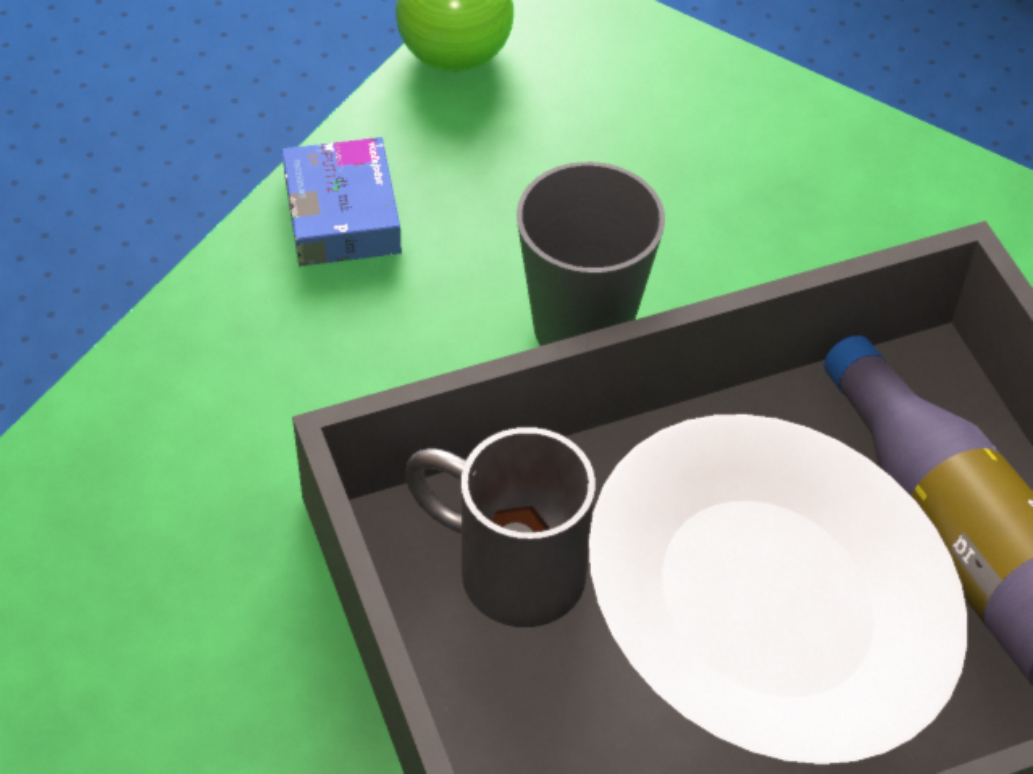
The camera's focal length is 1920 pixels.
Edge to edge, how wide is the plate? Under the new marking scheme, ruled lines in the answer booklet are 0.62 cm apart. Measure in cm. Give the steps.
Depth ≈ 92.0 cm
Edge pixels: (635, 446), (918, 729)
Apparent size = √((918 - 635)² + (729 - 446)²) = 400 px
Actual size = depth × apparent size / focal length = 92.0 × 400 / 1920 = 19.2 cm
